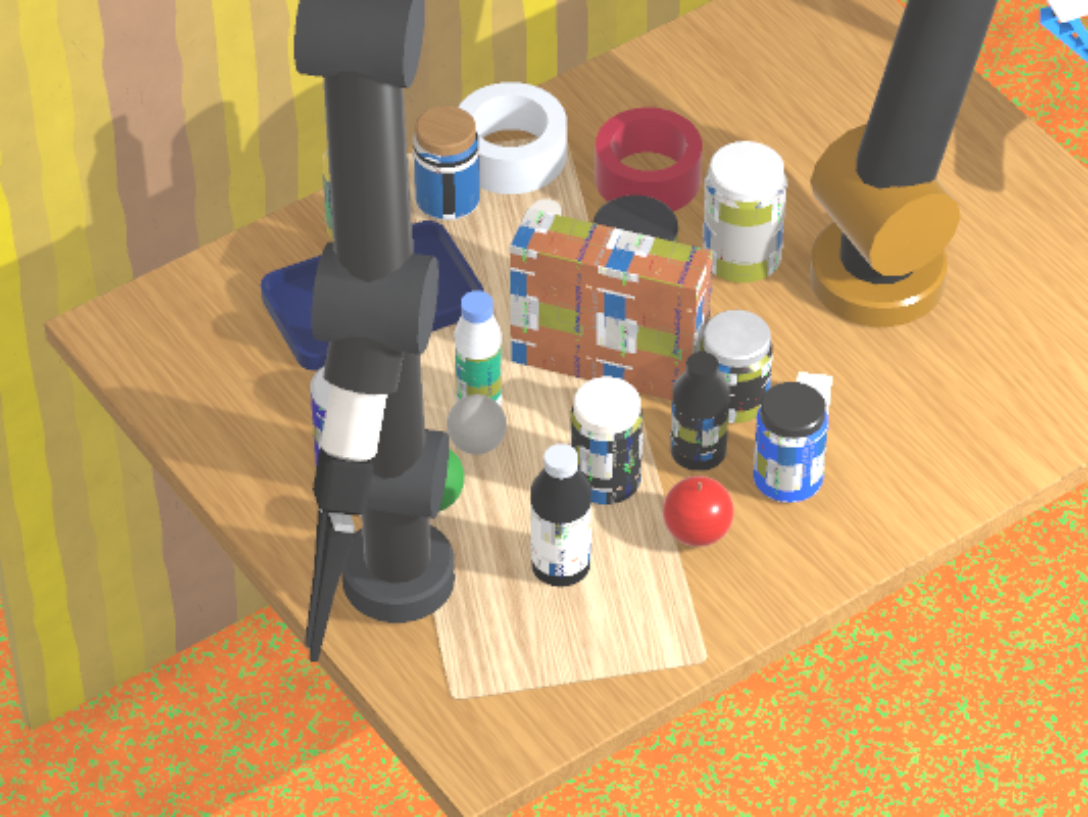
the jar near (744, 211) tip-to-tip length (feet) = 0.5
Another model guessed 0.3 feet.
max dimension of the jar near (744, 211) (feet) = 0.5
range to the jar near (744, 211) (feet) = 11.7
